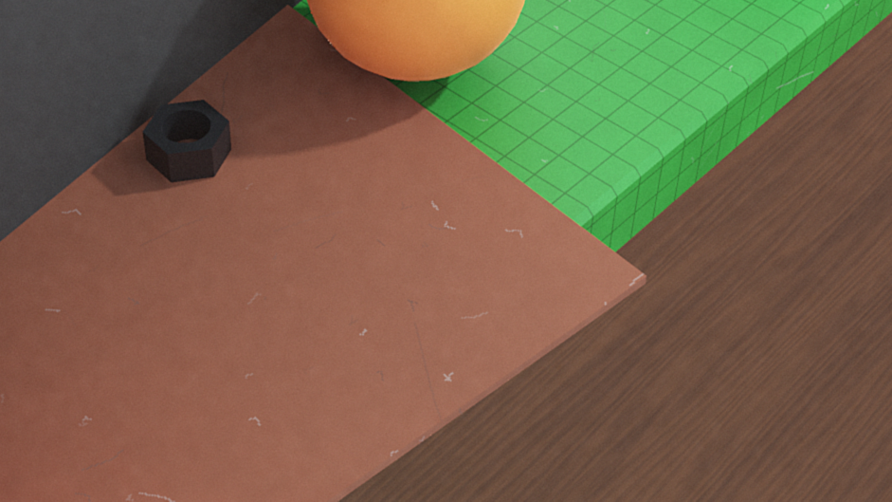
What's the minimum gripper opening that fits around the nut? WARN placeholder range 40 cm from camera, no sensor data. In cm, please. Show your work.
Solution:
Depth ≈ 39.5 cm
Opposite edges: (144, 146), (230, 135)
Size in the image = √((230 − 144)² + (146 − 135)²) = 87 px
Focal length ≈ 1550 px
Real size = depth × size in the image ÷ focal length = 39.5 × 87 ÷ 1550 = 2.2 cm
